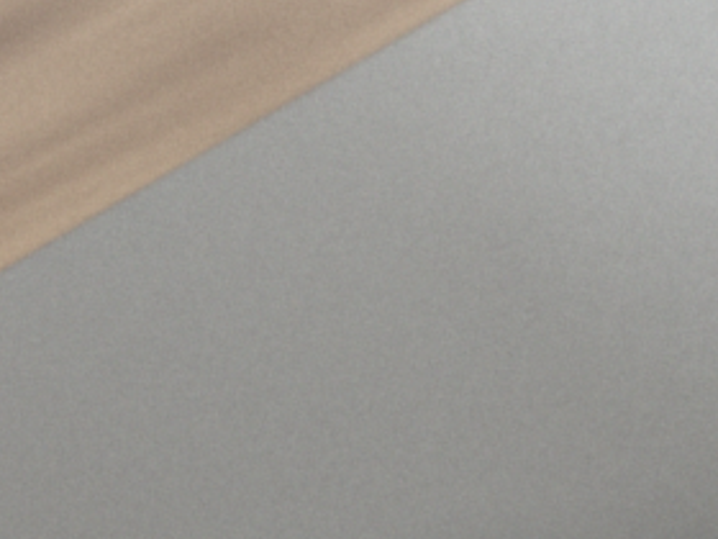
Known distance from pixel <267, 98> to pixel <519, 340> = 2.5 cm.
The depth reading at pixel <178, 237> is 8.7 cm.
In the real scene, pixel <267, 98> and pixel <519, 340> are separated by 2.5 cm, point to point.
